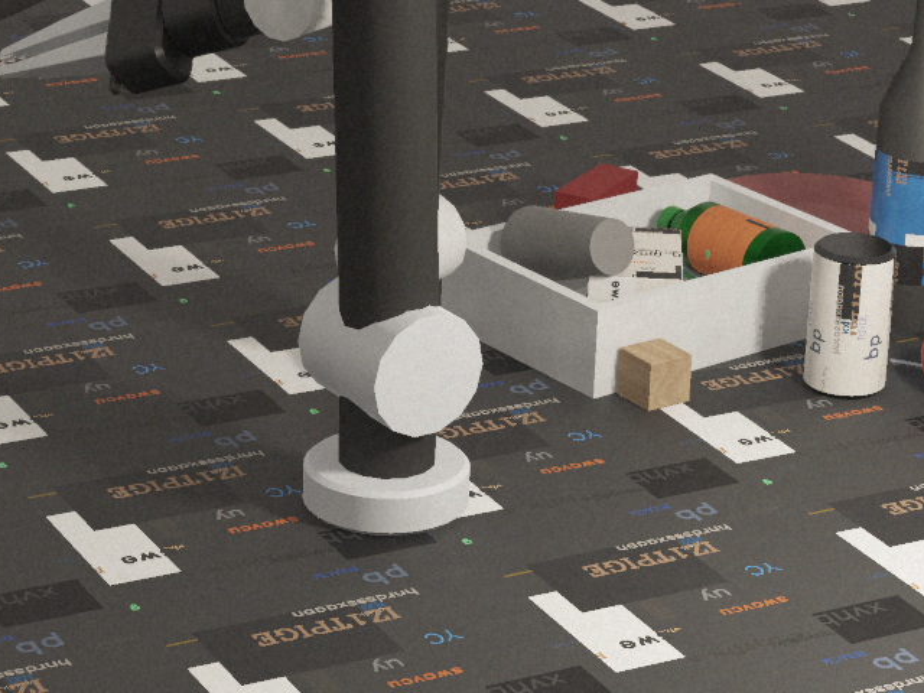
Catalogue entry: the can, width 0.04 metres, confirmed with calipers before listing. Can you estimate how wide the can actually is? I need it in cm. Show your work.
Actual span ≈ 4.0 cm (your figure)
No estimate is needed, so the answer is 4.0 cm.
